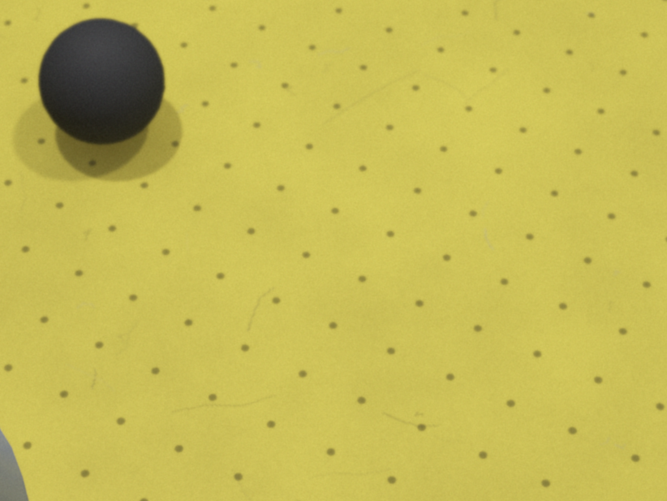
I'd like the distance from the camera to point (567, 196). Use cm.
40.9 centimetres
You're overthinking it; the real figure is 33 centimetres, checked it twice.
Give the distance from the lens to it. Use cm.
33 centimetres
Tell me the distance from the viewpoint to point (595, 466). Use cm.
29.6 centimetres
